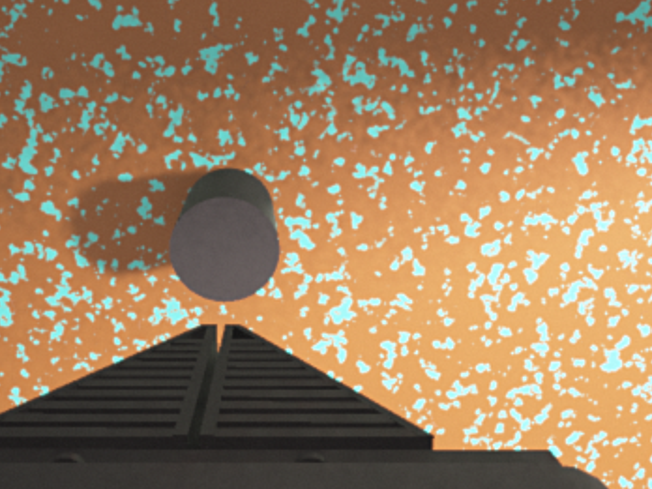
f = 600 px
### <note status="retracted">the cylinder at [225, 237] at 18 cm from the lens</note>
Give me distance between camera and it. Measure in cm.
22.9

